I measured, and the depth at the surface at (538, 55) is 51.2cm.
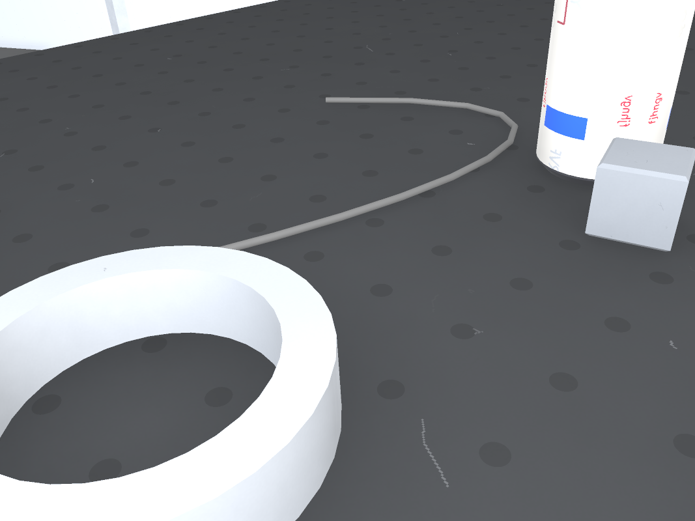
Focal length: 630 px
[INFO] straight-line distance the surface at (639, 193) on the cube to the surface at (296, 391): 16.7cm.
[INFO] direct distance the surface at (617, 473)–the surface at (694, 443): 2.6cm.
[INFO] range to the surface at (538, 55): 51.2cm.
